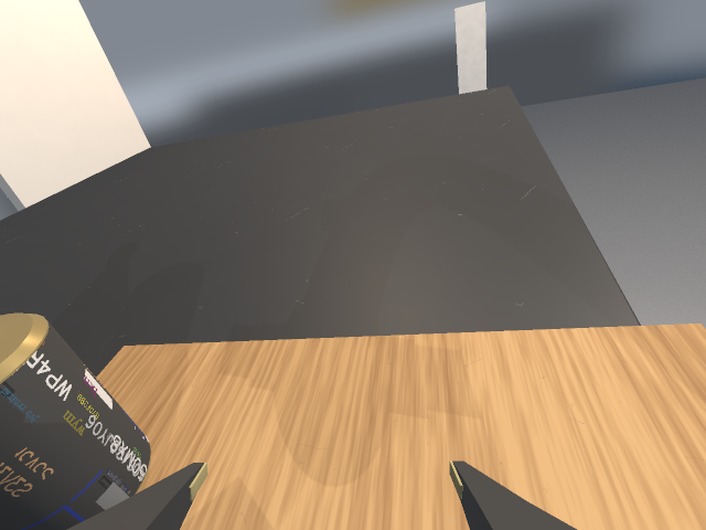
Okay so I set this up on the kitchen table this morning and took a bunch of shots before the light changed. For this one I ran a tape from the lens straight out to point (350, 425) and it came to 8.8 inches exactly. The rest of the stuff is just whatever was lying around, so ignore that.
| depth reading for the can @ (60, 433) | 6.9 inches. |
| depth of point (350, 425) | 8.8 inches. |
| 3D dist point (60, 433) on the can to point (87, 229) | 22.9 inches. |
